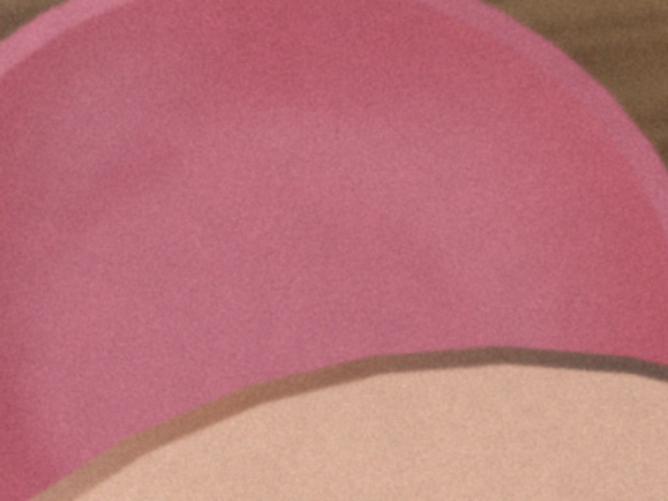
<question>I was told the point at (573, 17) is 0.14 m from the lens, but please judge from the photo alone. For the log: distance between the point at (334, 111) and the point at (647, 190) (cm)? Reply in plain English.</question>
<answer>Taking depth into account, the point at (334, 111) and the point at (647, 190) are 3.5 cm apart.</answer>
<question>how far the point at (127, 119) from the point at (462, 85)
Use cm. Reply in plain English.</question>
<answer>Taking depth into account, the point at (127, 119) and the point at (462, 85) are 3.5 cm apart.</answer>
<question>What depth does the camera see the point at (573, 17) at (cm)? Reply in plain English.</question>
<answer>The point at (573, 17) has a depth from the camera of 25.5 cm.</answer>
